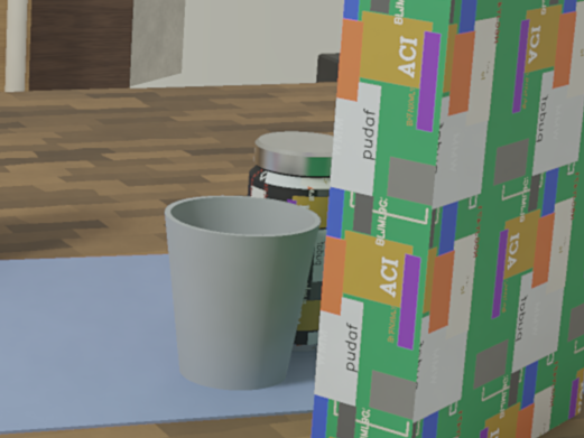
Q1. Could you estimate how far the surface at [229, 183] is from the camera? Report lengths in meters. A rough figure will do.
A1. 1.5

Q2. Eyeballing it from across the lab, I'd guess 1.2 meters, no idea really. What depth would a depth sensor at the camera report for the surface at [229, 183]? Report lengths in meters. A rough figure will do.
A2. 1.5

